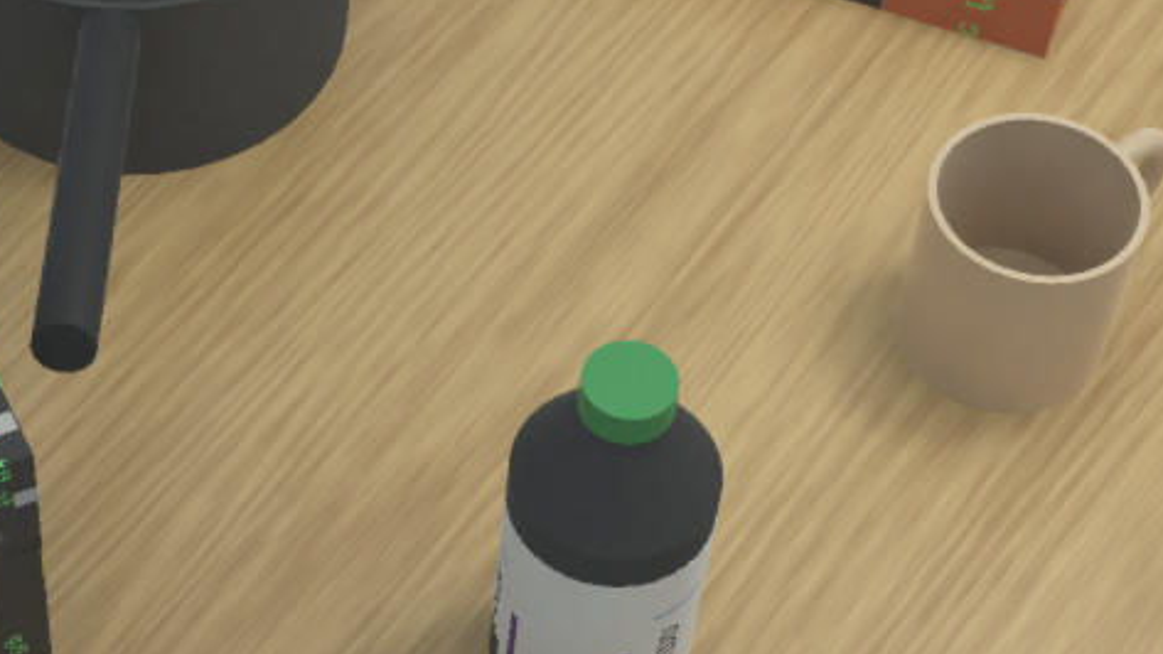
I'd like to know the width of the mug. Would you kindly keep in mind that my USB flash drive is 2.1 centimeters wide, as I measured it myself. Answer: ~7 centimeters.
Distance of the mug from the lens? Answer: ~125 centimeters.
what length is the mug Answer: ~11 centimeters.
